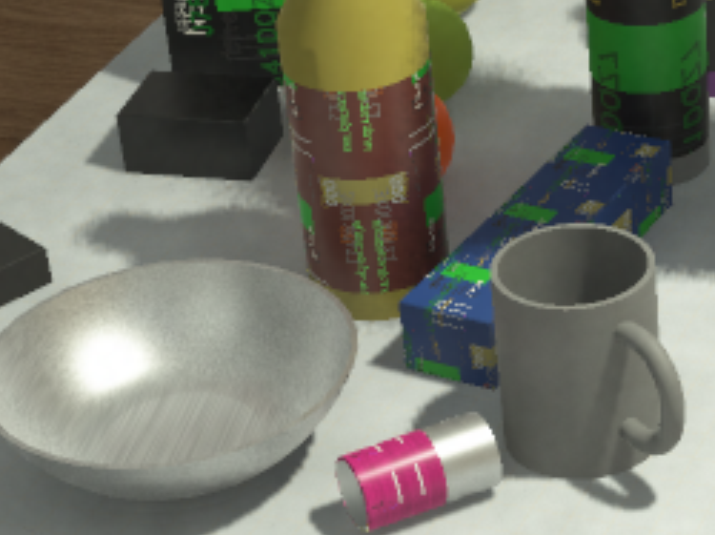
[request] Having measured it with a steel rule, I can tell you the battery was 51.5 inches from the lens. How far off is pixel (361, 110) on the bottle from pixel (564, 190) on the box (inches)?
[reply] 5.7
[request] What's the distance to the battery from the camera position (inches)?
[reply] 51.5
